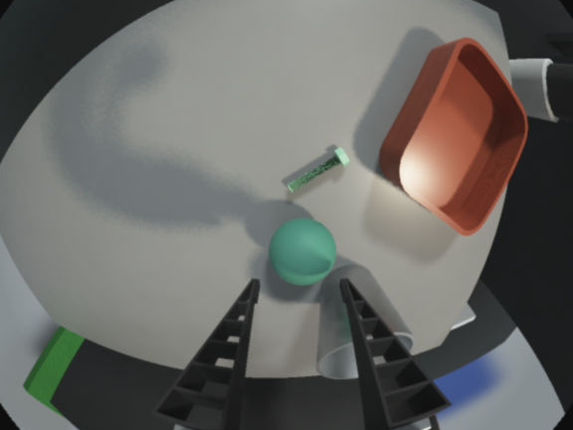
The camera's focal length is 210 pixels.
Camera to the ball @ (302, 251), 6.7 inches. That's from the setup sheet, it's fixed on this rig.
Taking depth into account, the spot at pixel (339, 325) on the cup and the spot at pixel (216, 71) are 10.1 inches apart.
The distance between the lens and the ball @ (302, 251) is 6.7 inches.
